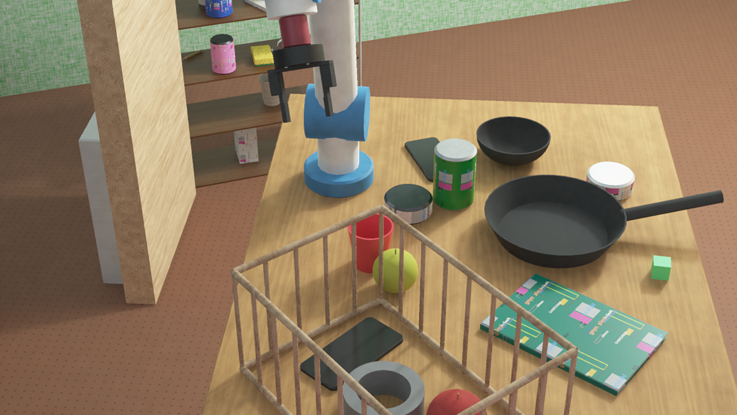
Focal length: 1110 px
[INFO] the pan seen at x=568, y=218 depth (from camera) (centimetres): 194
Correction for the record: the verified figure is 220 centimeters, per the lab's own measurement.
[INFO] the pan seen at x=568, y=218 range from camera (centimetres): 220
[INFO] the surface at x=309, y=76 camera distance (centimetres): 490
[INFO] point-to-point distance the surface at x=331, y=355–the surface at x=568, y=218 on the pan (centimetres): 61
